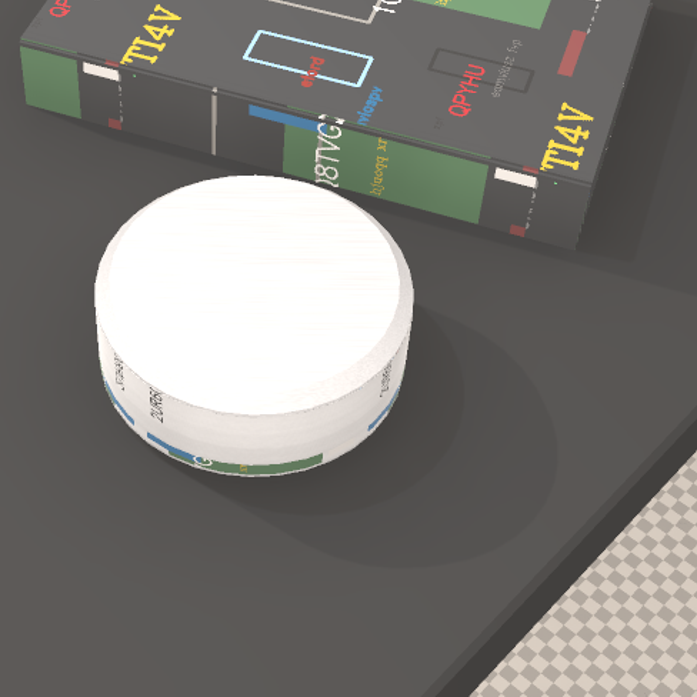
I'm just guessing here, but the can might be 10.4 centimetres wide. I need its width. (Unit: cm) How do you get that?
Depth ≈ 41.1 cm
Endpoints: (97, 326), (410, 326)
Size in the image = 410 − 97 = 313 px
Focal length ≈ 1580 px
Physical size = depth × size in the image ÷ focal length = 41.1 × 313 ÷ 1580 = 8.1 cm
